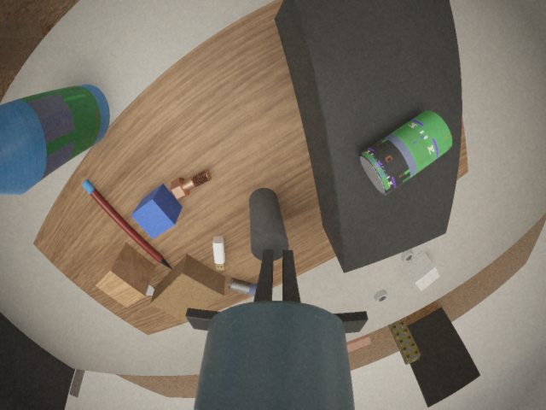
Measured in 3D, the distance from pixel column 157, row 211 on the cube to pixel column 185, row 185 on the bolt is 3 centimetres.
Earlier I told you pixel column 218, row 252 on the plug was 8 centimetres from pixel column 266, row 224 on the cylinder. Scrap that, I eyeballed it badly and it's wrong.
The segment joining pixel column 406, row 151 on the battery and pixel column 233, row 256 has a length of 19 centimetres.
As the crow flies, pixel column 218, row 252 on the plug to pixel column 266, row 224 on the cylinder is 9 centimetres.
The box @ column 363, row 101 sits 11 centimetres from the camera.
